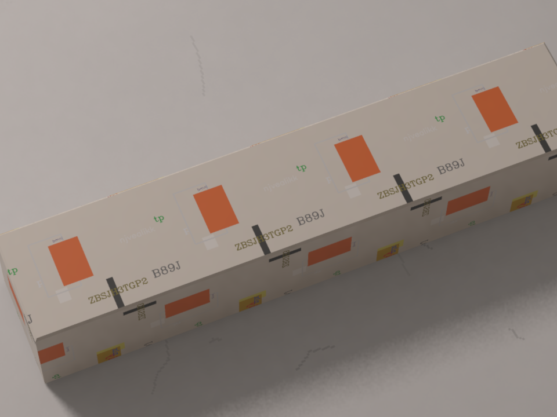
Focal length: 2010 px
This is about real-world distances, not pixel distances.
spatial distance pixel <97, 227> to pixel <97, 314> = 3.2 centimeters.
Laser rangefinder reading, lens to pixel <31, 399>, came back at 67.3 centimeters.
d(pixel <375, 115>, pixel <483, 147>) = 3.8 centimeters.
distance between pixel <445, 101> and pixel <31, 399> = 17.4 centimeters.
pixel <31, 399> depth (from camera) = 67.3 centimeters.
